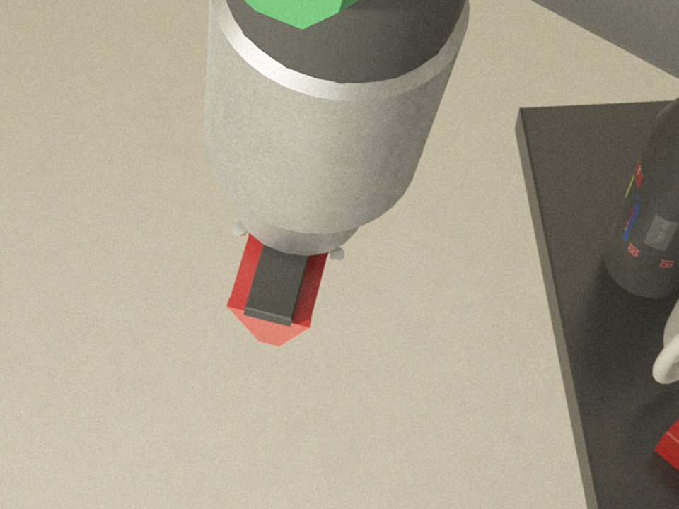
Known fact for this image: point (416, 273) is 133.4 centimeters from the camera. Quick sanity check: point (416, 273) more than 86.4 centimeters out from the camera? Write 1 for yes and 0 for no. 1
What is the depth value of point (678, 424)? 50.4 centimeters
